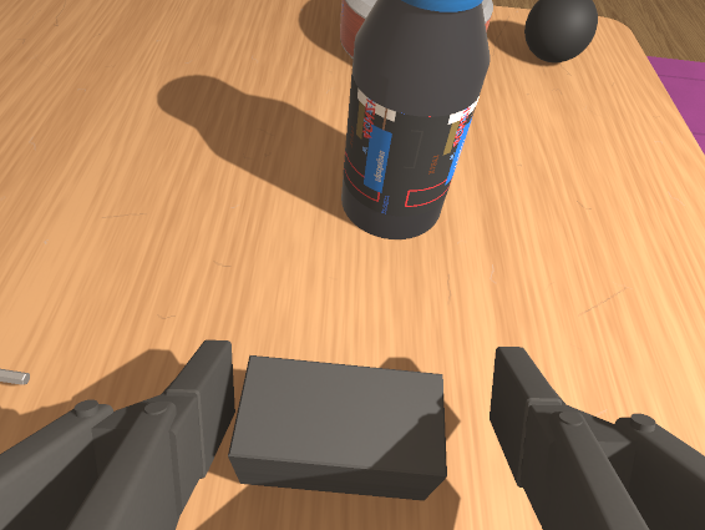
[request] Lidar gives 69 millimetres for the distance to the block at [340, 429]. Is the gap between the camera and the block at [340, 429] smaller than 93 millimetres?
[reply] yes
